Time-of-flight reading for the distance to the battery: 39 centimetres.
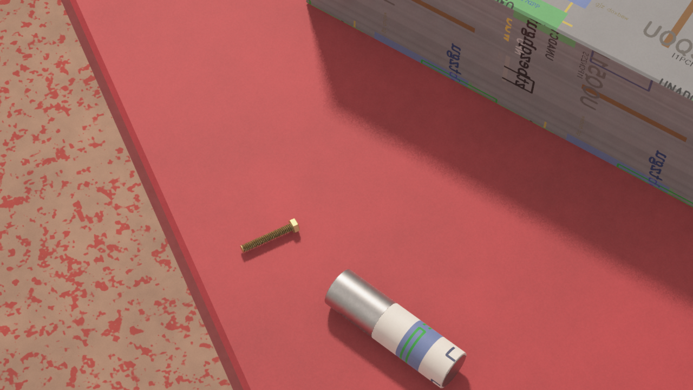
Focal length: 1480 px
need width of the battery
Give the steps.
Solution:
Depth ≈ 39.0 cm, as given
Edge pixels: (382, 345), (407, 311)
Size in the image = √((407 − 382)² + (345 − 311)²) = 42 px
True size = depth × size in the image ÷ focal length = 39.0 × 42 ÷ 1480 = 1.1 cm
